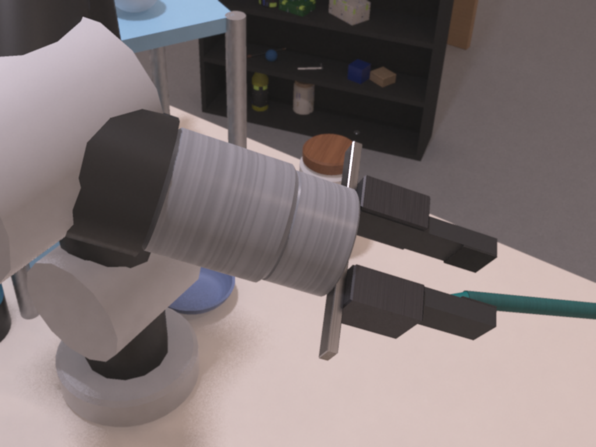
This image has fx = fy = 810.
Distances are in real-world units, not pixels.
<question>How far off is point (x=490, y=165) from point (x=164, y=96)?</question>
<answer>Straight line: 184.4 cm.</answer>
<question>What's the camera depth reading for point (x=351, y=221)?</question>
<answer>That's 42 cm.</answer>
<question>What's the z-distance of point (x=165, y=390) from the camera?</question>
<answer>It's roughly 71.1 cm from the lens.</answer>
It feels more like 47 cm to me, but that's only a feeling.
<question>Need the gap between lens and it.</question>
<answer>The depth is 71.1 cm.</answer>
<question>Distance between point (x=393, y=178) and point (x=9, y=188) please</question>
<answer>It comes to 228.7 cm.</answer>
